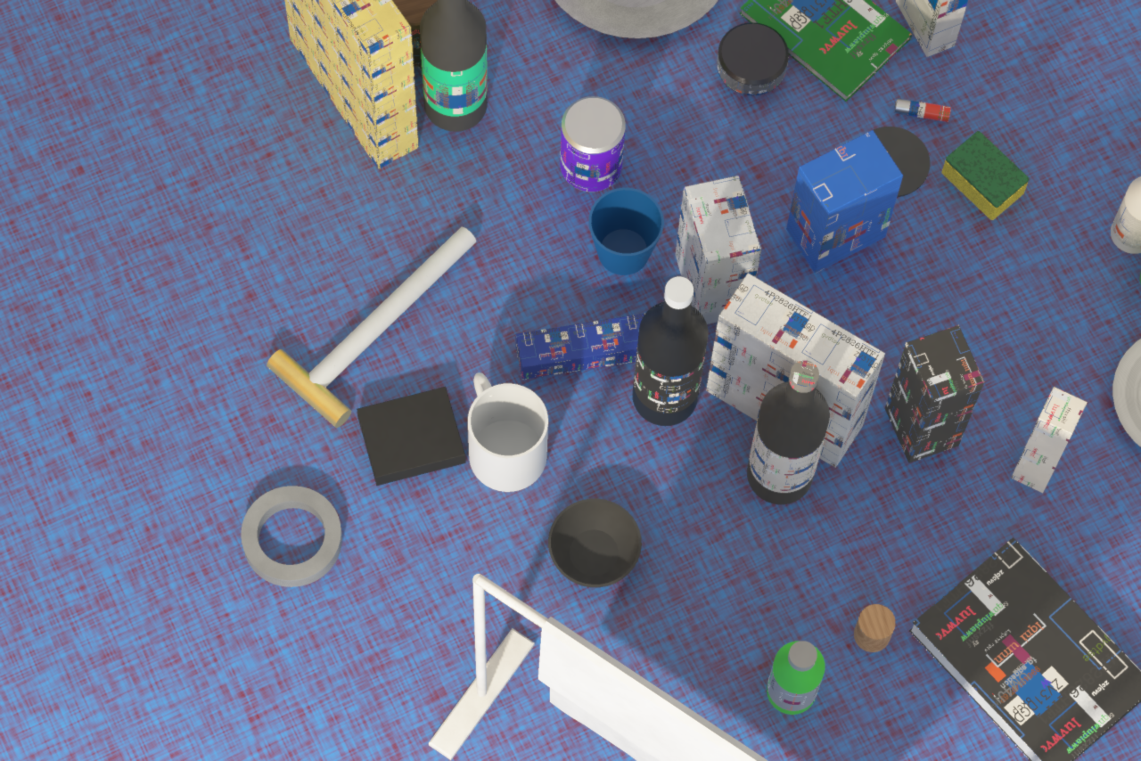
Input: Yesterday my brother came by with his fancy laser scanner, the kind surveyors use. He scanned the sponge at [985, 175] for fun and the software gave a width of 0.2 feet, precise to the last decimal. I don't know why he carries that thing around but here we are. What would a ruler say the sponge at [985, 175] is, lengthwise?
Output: ~0.3 feet
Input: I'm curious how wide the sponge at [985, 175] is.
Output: 0.2 feet
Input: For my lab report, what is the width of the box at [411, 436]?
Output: ~0.3 feet
